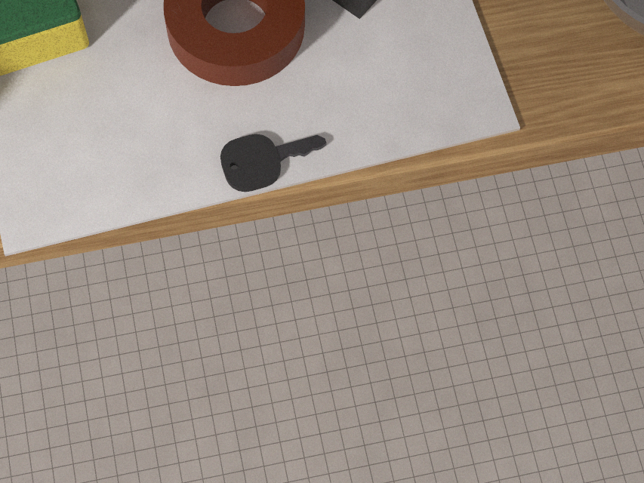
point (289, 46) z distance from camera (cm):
60.3
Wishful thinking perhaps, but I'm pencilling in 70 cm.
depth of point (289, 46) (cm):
60.3
